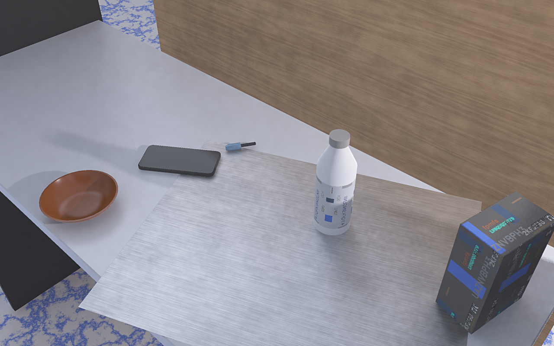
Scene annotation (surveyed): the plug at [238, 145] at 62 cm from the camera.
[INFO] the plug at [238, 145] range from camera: 62 cm
